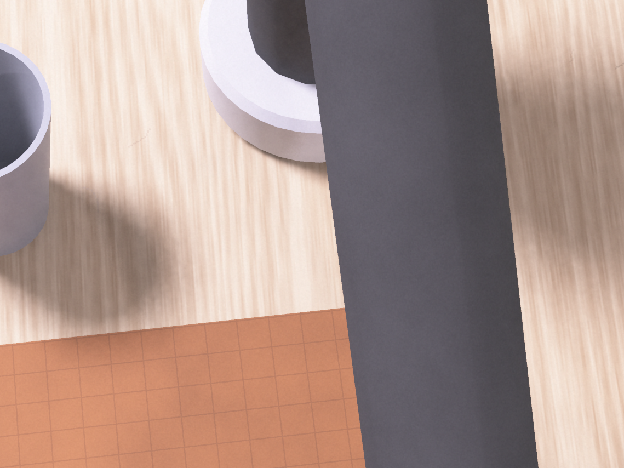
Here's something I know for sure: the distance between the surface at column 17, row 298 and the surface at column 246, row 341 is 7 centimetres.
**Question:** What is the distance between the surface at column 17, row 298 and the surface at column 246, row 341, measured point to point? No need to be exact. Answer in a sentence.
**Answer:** It comes to 7 centimetres.

